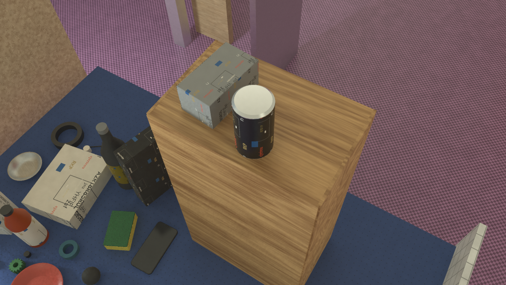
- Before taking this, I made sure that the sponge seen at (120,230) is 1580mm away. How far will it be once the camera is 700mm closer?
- 880mm
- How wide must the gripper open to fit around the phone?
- 90mm
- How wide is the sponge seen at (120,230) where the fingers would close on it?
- 100mm
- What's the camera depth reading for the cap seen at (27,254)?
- 1566mm
